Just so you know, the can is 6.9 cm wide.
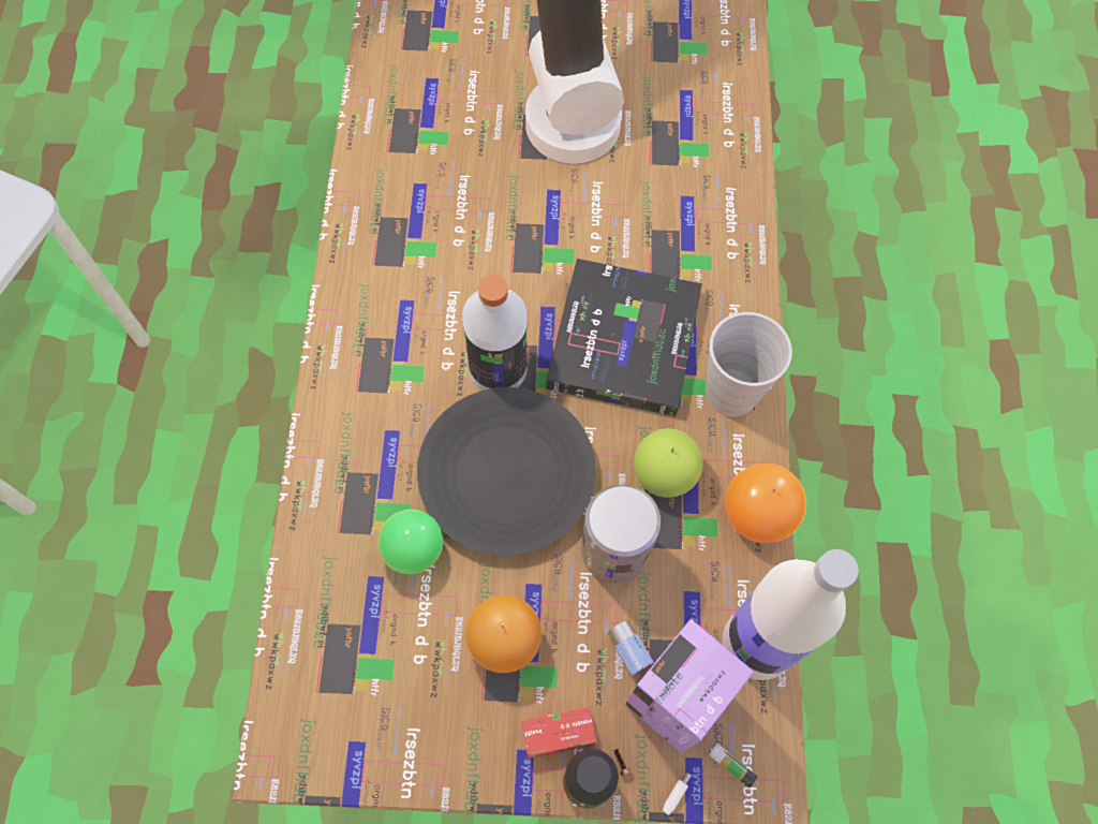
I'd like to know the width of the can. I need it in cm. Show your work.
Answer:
Real span = 6.9 cm (from the question)
There's nothing to calculate: the width is 6.9 cm.
